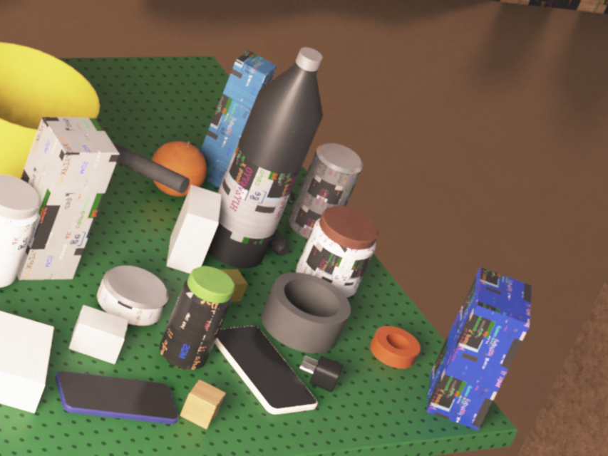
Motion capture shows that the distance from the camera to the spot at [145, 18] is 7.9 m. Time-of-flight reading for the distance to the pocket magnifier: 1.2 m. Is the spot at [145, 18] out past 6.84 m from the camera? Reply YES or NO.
YES
